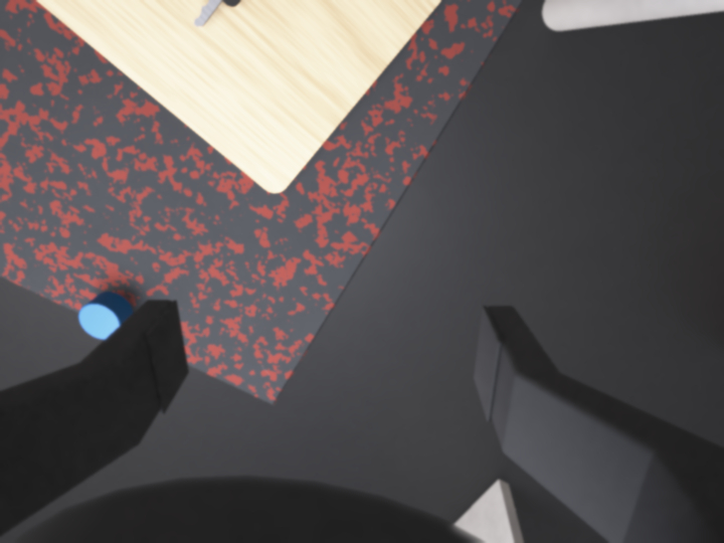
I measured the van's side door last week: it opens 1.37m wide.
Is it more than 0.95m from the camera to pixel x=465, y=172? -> yes
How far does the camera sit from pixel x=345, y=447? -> around 1.73m
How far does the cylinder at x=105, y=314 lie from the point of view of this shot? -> around 0.39m
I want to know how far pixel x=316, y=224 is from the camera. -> around 0.37m
